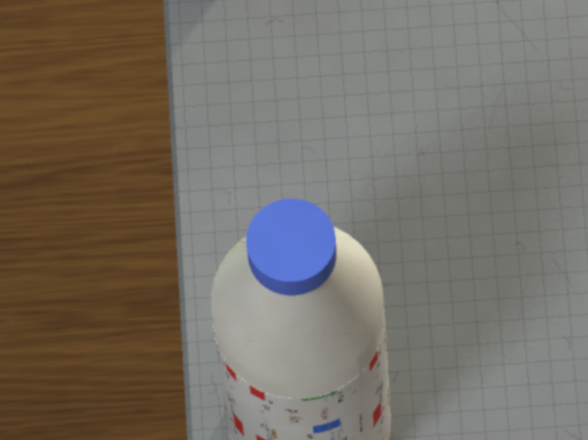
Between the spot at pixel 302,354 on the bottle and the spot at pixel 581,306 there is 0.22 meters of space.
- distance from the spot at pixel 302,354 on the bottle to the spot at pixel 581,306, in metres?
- 0.22 meters
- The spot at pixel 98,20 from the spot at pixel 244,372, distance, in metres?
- 1.44 meters
